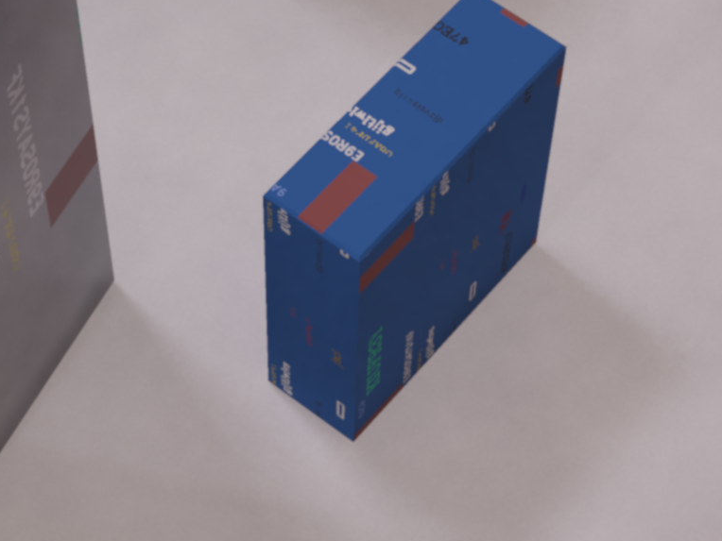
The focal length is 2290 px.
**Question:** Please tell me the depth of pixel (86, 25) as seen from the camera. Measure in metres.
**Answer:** 0.64 metres

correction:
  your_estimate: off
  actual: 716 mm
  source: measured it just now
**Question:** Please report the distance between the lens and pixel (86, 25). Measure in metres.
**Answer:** 0.716 metres

